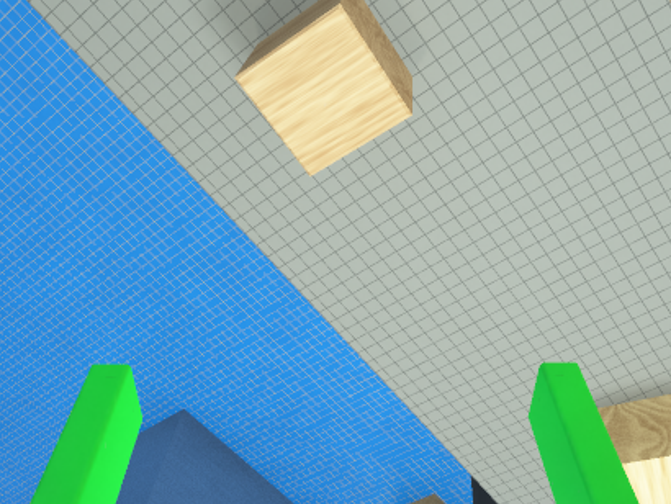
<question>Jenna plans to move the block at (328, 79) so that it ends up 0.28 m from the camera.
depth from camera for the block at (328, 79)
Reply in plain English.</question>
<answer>0.241 m.</answer>
